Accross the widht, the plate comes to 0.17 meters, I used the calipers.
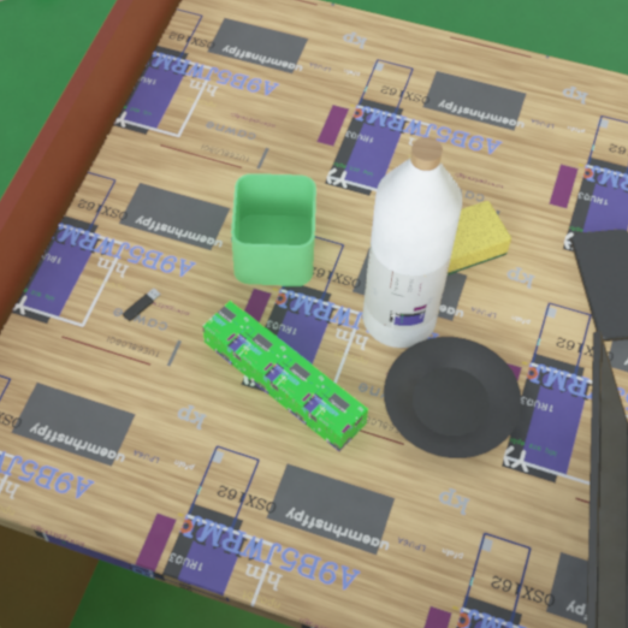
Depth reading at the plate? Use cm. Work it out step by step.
Real span ≈ 17.0 cm, as given
Edges: (384, 397), (520, 397)
Apparent span = 520 - 384 = 136 px
Focal length ≈ 1170 px
Depth = focal length × real span / apparent span = 1170 × 17.0 / 136 = 146.2 cm
